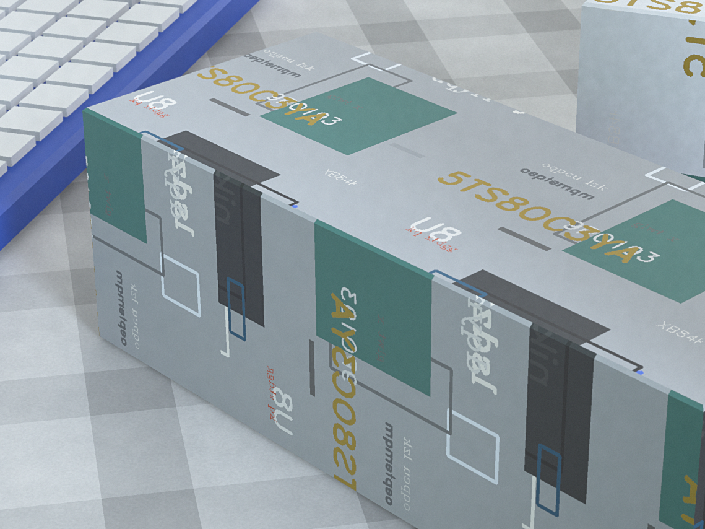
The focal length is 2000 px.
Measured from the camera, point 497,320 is 40 cm away.
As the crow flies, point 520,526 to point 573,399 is 4 cm.
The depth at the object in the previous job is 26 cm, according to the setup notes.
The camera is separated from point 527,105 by 66 cm.
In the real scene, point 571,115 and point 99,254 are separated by 20 cm, point to point.
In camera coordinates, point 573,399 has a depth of 39 cm.
